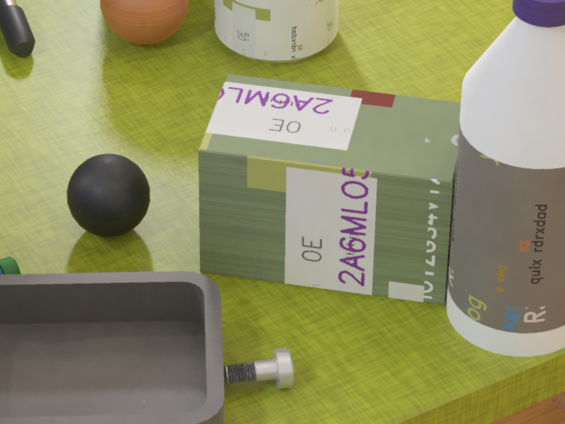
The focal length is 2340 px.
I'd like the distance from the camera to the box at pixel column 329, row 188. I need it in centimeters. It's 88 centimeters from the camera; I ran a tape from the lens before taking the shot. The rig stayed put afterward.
In camera coordinates, the box at pixel column 329, row 188 has a depth of 88 centimeters.
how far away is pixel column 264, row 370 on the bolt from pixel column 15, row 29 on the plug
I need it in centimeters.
Measured point to point, pixel column 15, row 29 on the plug and pixel column 264, row 370 on the bolt are 25 centimeters apart.
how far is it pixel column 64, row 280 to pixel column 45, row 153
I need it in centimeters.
In the real scene, pixel column 64, row 280 and pixel column 45, row 153 are separated by 11 centimeters, point to point.
